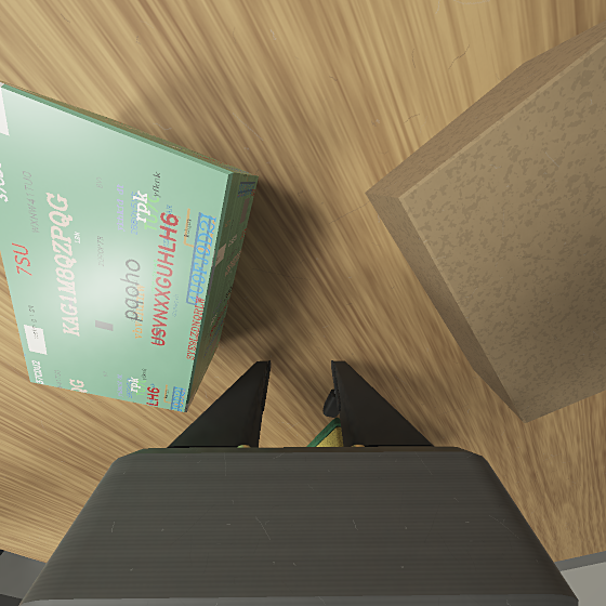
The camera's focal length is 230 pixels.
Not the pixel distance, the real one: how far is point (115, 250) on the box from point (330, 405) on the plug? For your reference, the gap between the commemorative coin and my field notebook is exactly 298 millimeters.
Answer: Around 130 millimeters.
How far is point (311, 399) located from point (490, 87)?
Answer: Around 166 millimeters.
